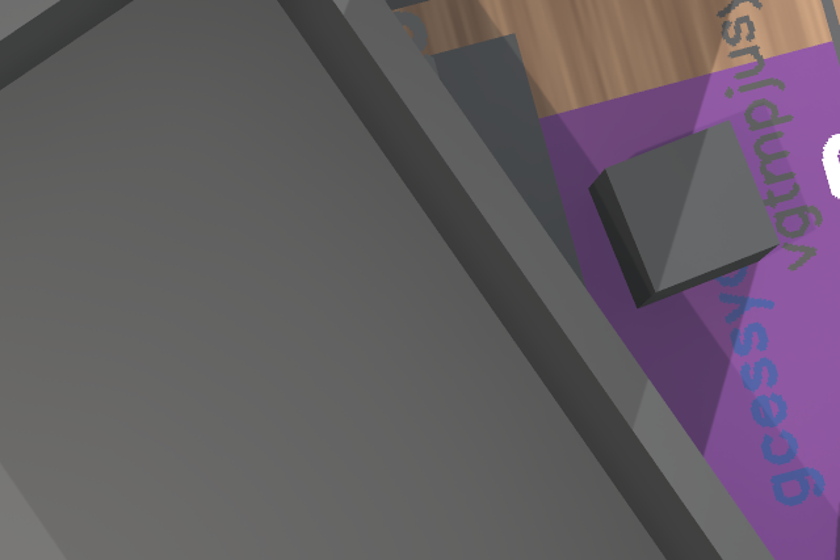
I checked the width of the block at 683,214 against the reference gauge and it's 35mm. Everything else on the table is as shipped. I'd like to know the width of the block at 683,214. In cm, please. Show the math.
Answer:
True span ≈ 3.5 cm (from the question)
So the width is 3.5 cm.
